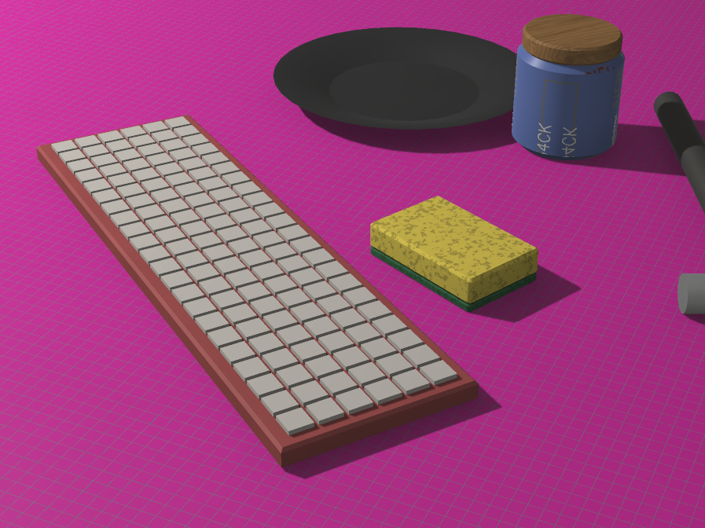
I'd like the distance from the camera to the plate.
47in
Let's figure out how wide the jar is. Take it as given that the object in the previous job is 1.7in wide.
3.4in
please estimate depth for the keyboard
33.4in
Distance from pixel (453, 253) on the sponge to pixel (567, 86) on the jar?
8.5in
